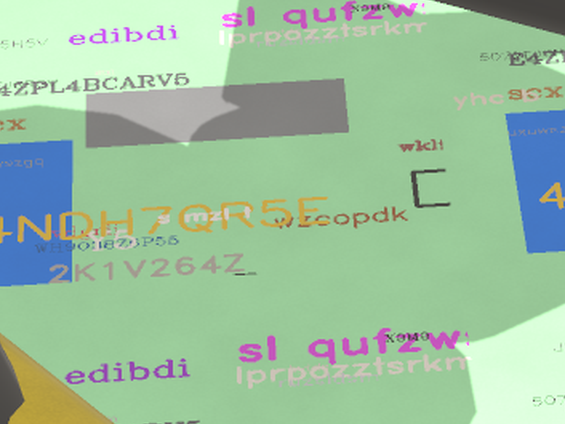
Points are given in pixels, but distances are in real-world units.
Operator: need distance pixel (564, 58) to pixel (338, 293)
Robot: 123 millimetres
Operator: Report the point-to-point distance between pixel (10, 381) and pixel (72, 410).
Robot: 16 millimetres
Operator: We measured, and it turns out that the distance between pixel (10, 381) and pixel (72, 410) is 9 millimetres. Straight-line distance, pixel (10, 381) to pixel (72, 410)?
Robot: 9 millimetres
